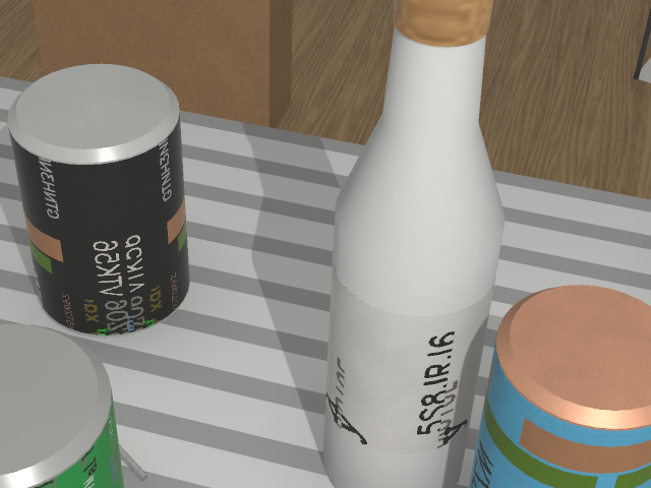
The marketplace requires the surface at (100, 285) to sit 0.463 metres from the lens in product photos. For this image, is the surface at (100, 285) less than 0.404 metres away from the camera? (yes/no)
No
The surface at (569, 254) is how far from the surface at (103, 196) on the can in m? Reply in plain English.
The vector from the surface at (103, 196) on the can to the surface at (569, 254) has a length of 0.252 metres.
